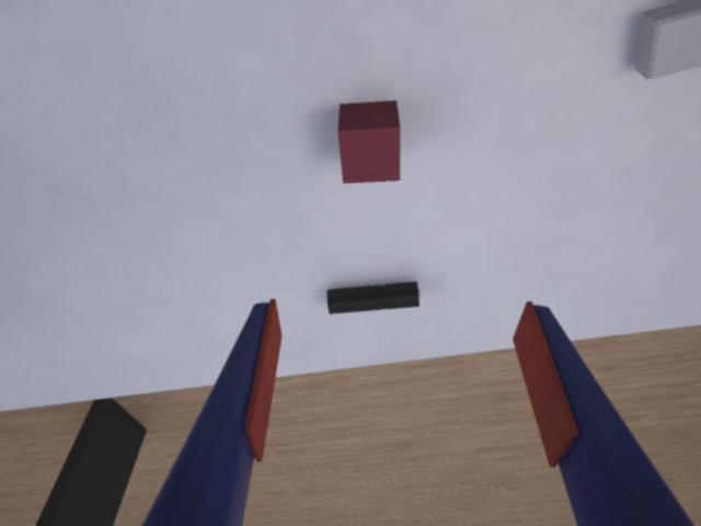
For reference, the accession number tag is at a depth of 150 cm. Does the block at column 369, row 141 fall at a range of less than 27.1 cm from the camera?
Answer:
Yes.
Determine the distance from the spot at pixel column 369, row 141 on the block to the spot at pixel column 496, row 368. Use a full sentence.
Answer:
The straight-line distance between the spot at pixel column 369, row 141 on the block and the spot at pixel column 496, row 368 is 148.4 cm.
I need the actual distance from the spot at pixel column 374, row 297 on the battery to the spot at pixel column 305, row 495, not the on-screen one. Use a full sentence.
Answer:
In the real scene, the spot at pixel column 374, row 297 on the battery and the spot at pixel column 305, row 495 are separated by 236.7 cm, point to point.
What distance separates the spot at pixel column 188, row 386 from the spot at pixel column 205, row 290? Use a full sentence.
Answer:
The straight-line distance between the spot at pixel column 188, row 386 and the spot at pixel column 205, row 290 is 13.8 cm.
